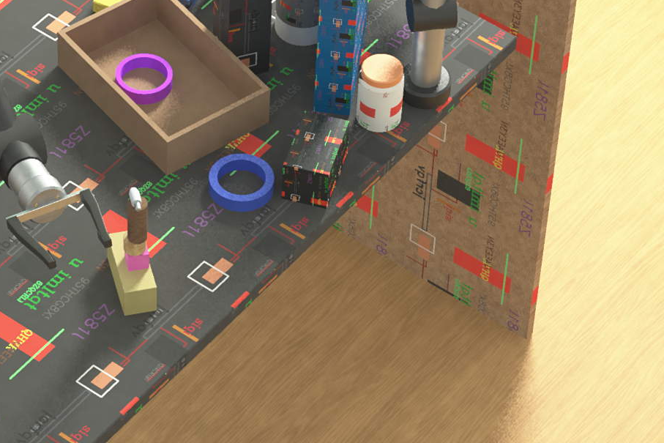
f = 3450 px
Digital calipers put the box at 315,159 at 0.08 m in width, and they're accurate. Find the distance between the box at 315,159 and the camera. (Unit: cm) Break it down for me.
True size: about 8.0 cm (from the question)
Edges: (289, 149), (341, 169)
Size in pixels = sqrt((341 - 289)^2 + (169 - 149)^2) = 56 px
Distance = focal length * true size / size in pixels = 3450 * 8.0 / 56 = 492.9 cm
